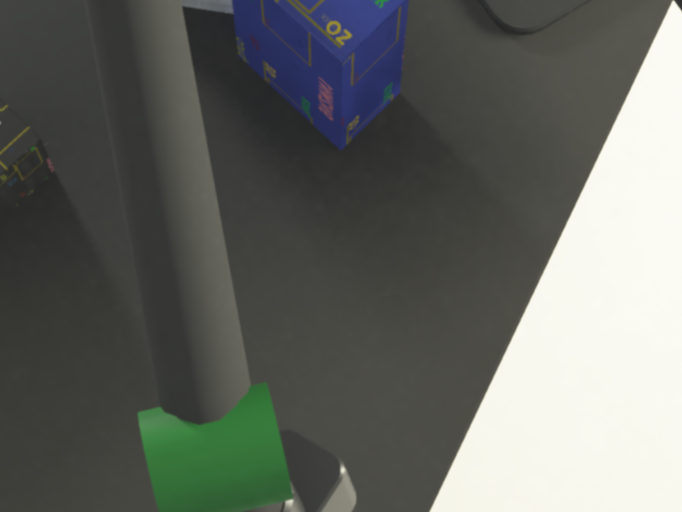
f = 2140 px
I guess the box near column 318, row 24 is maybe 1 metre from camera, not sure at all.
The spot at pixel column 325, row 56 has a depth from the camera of 1.3 metres.
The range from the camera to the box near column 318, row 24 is 1.3 metres.
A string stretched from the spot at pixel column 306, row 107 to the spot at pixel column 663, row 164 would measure 1 metre.
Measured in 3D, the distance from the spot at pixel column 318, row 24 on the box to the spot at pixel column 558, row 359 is 1.1 metres.
